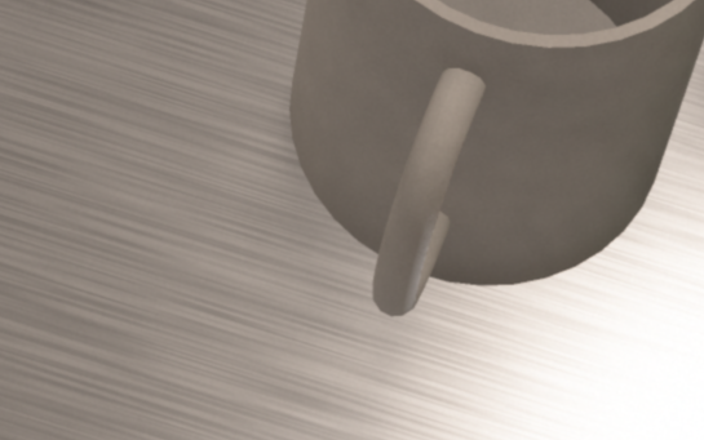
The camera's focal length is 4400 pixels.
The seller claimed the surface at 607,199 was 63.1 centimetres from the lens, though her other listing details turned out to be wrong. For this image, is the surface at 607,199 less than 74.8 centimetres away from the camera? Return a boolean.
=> False
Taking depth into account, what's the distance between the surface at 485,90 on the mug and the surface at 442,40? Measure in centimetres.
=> About 1.8 centimetres.
